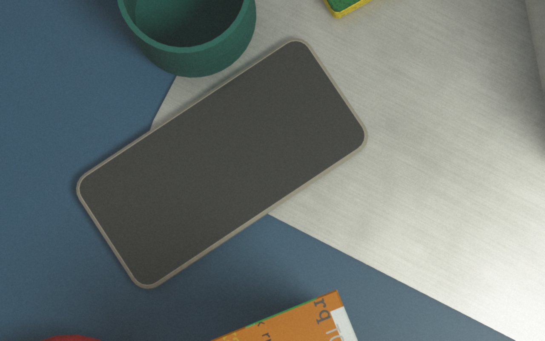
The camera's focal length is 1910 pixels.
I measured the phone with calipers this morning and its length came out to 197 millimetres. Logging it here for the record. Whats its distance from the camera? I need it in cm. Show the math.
Actual span: about 19.7 cm, as given
Edges: (105, 240), (338, 86)
Span in pixels = sqrt((338 - 105)^2 + (240 - 86)^2) = 279 px
Depth = focal length * actual span / span in pixels = 1910 * 19.7 / 279 = 134.9 cm
